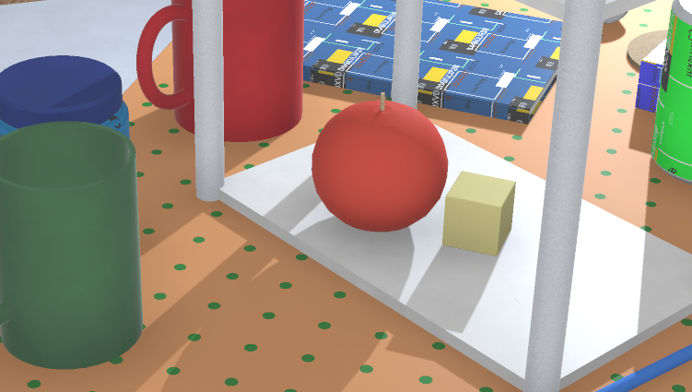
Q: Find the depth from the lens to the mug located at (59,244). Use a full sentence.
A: The mug located at (59,244) is at a depth of 29.3 in.
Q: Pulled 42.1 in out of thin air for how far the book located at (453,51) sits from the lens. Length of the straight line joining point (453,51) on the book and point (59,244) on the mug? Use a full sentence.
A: The direct distance between point (453,51) on the book and point (59,244) on the mug works out to 17.4 in.
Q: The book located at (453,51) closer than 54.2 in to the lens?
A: Yes
